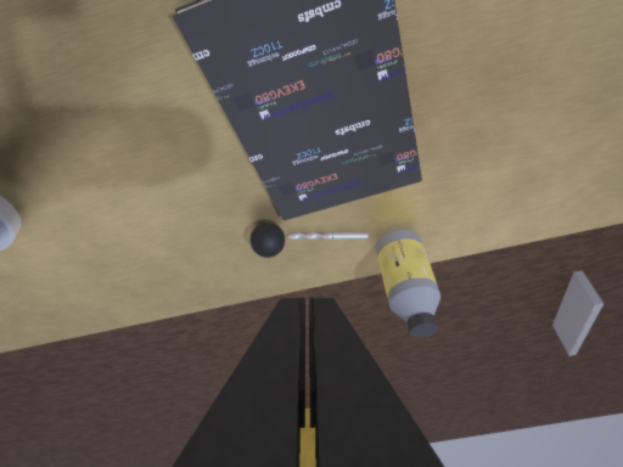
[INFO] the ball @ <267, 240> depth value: 44.1 centimeters
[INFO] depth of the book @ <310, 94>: 34.1 centimeters
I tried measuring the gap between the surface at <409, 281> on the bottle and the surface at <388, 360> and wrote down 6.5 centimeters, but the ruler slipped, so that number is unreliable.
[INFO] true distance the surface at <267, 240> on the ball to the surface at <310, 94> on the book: 16.5 centimeters
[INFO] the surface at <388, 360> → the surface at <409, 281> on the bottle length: 237.6 centimeters
